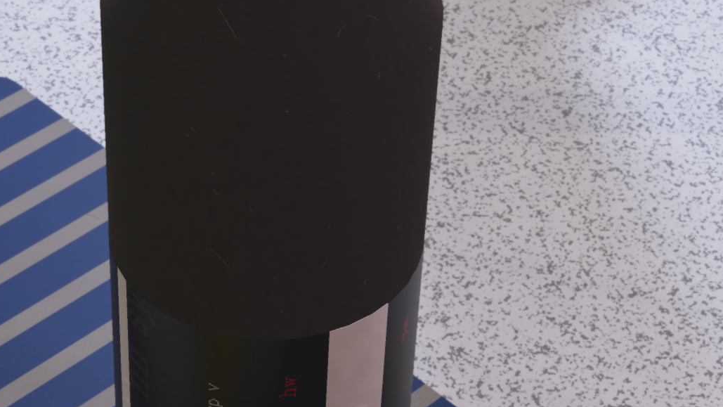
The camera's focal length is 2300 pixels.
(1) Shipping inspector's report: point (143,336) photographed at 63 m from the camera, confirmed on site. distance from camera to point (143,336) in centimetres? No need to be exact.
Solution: Roughly 63 cm. The 63 m figure must have the wrong number or unit.
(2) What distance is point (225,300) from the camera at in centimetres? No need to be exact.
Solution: Around 60 cm.
